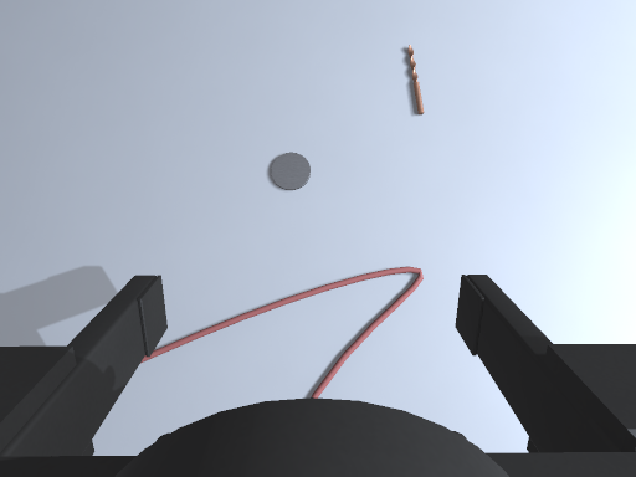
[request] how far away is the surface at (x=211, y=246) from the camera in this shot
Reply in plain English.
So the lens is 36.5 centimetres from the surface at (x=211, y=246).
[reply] You said it's 36.5 centimetres.
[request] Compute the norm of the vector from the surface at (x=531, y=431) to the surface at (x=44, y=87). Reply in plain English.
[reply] 46.8 centimetres
